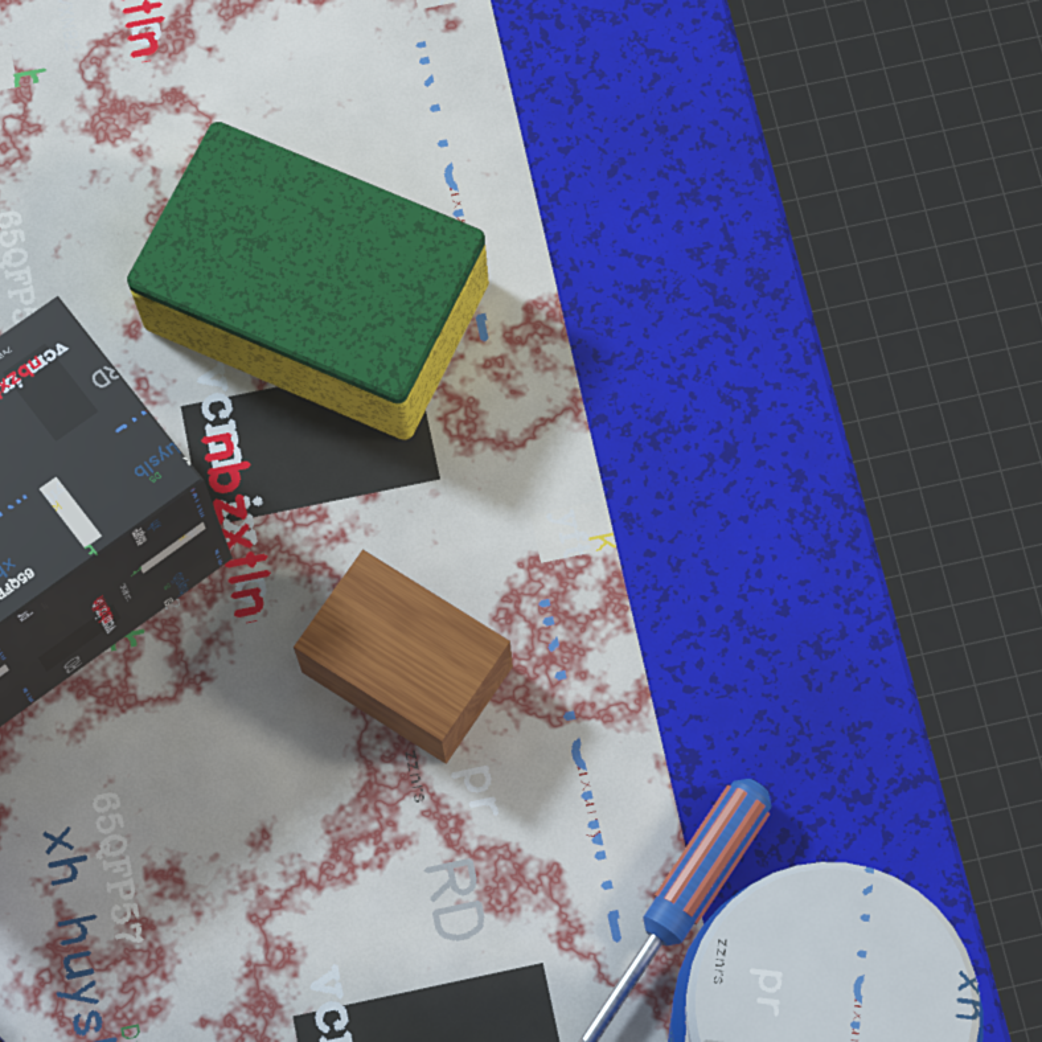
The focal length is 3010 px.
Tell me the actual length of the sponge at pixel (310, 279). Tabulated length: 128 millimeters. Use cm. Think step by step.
Actual size ≈ 12.8 cm (given)
So the length is 12.8 cm.
